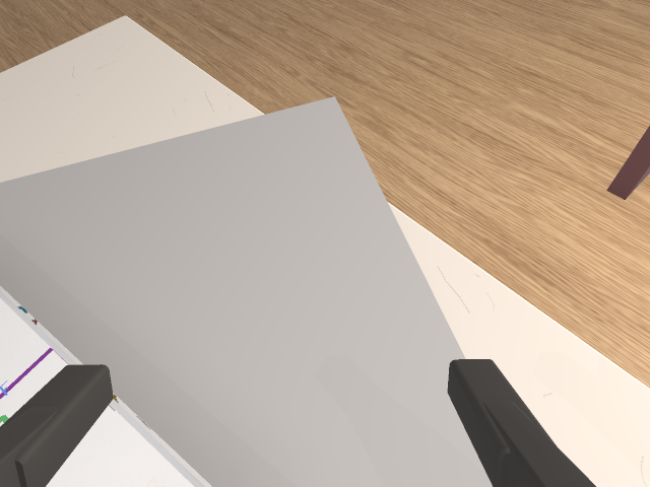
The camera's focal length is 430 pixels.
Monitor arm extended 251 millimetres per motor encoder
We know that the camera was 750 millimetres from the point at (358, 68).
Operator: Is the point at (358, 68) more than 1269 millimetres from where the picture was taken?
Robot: no
